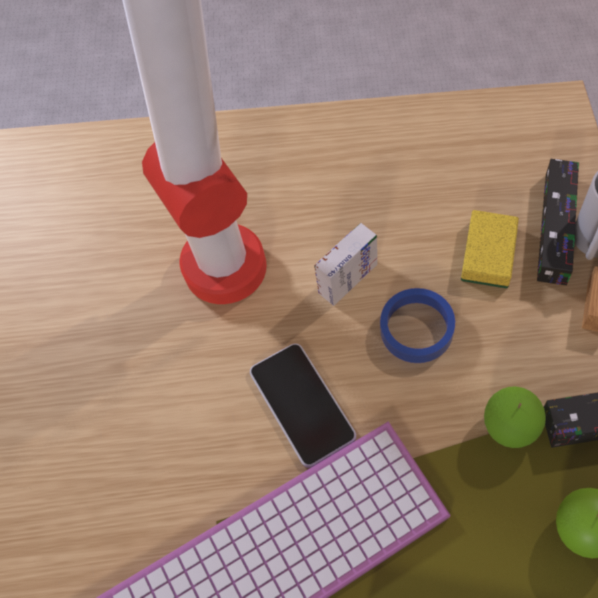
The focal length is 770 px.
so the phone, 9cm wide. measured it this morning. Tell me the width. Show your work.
True span ≈ 9.0 cm, as given
No estimate is needed, so the answer is 9.0 cm.
